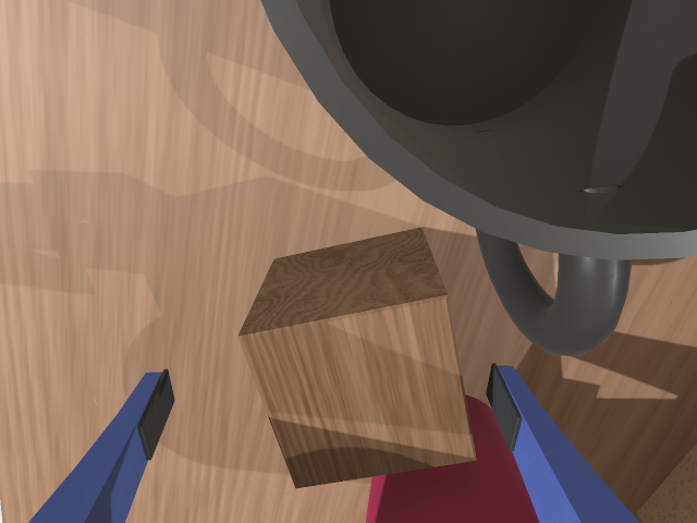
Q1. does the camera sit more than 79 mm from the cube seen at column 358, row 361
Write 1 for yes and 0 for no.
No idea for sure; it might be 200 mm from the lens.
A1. 1

